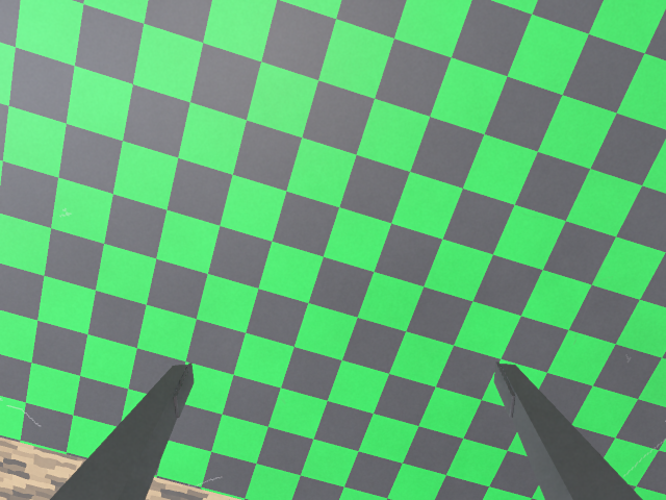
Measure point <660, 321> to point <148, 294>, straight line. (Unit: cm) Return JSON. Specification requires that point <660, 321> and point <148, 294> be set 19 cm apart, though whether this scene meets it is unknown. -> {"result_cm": 19.5}
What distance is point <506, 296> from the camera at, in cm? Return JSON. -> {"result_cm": 20.7}
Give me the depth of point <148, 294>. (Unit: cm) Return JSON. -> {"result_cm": 20.9}
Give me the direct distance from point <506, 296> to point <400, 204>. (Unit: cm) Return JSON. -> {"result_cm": 5.4}
